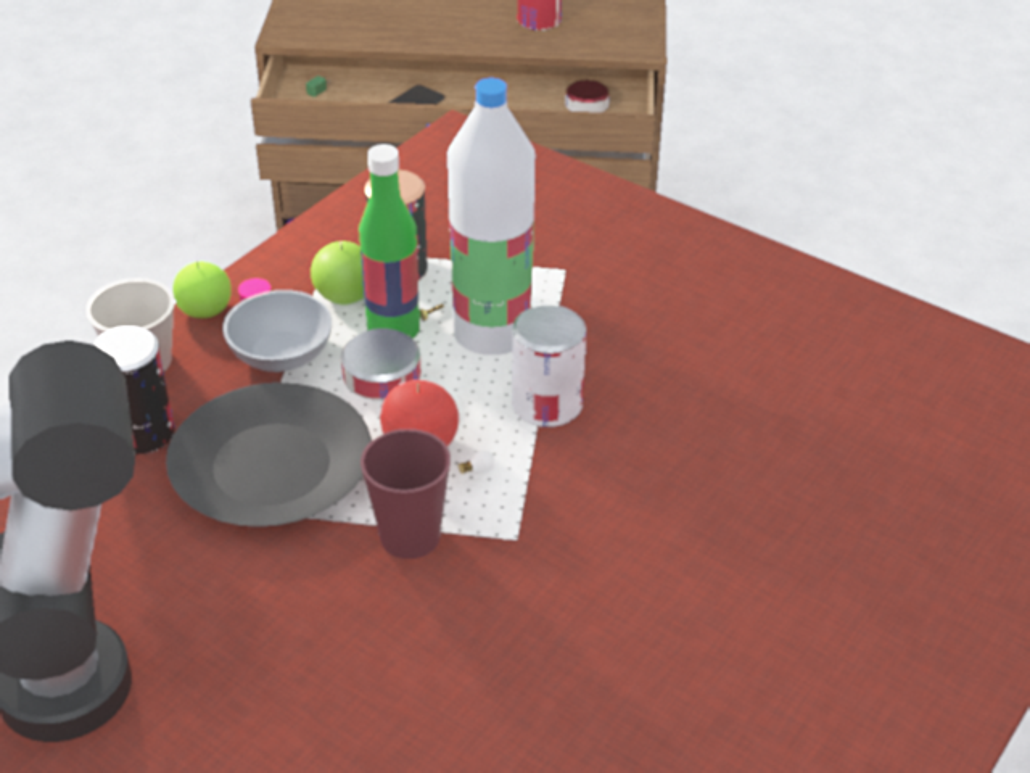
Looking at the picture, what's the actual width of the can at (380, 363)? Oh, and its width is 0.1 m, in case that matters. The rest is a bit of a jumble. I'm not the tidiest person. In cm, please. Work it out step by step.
Real size ≈ 10.0 cm (your figure)
So the width is 10.0 cm.
